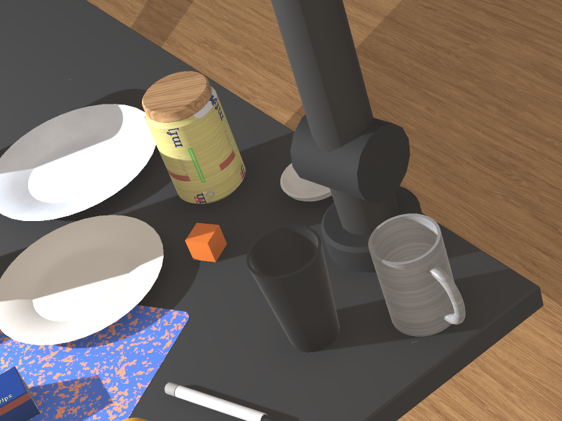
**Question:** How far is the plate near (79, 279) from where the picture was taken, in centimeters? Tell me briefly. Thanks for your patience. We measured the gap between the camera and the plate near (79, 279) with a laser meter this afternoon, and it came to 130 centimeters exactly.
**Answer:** No need to estimate: it's 130 centimeters.

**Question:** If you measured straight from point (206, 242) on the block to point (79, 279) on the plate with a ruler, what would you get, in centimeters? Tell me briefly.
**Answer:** It comes to 15.5 centimeters.

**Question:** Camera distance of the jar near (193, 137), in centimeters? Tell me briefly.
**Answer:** 128 centimeters.

